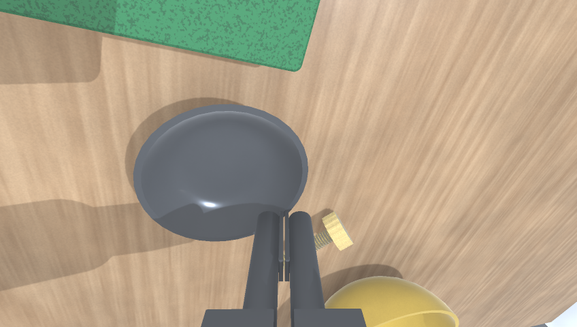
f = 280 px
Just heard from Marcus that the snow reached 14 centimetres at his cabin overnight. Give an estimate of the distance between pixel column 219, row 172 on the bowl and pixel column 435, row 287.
28 centimetres
